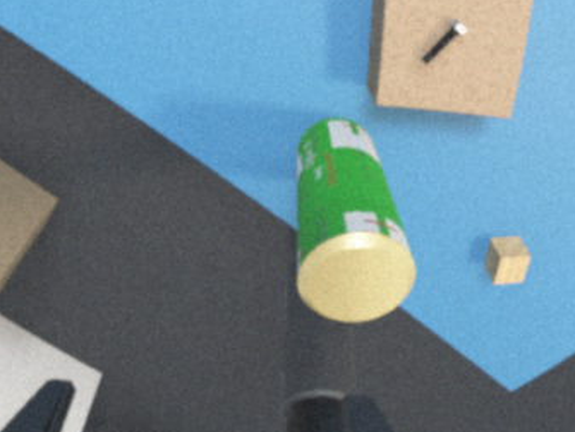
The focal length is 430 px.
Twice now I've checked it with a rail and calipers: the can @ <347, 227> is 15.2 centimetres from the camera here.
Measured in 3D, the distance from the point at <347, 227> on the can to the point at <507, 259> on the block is 17.2 centimetres.
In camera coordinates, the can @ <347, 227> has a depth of 15.2 centimetres.
